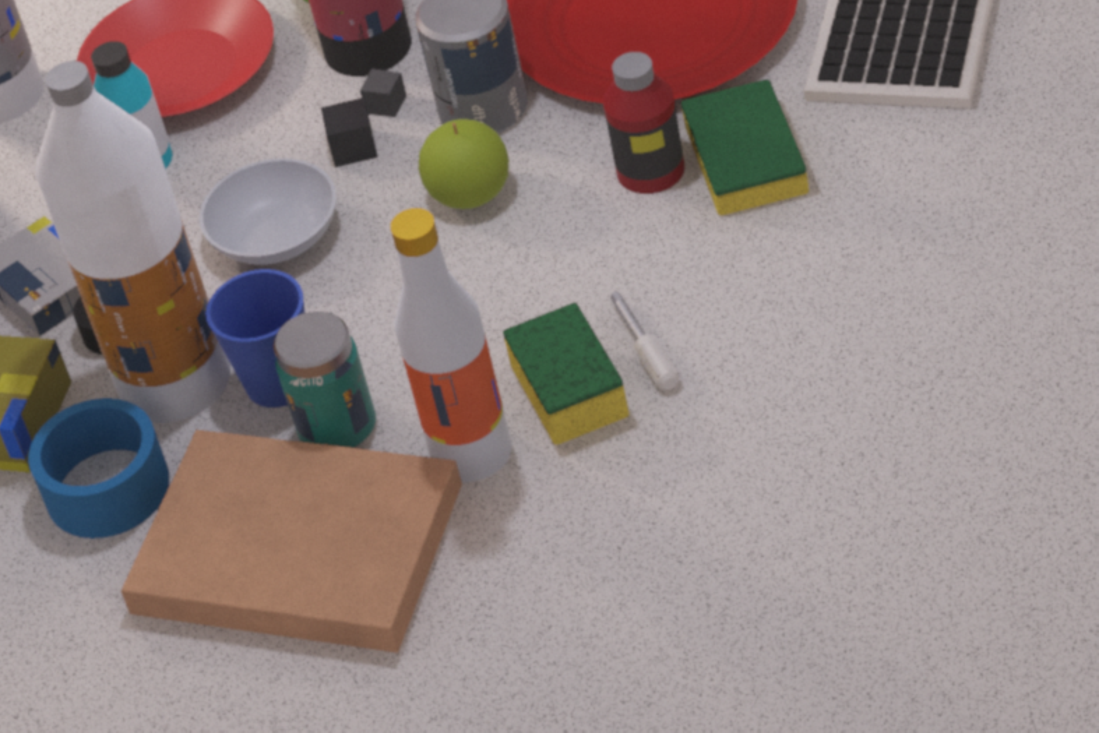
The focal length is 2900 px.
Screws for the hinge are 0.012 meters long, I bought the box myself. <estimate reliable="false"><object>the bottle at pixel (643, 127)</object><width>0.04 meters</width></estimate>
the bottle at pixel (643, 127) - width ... 0.05 meters.
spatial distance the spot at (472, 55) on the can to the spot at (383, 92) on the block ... 0.11 meters.
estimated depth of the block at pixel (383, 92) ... 2.36 meters.
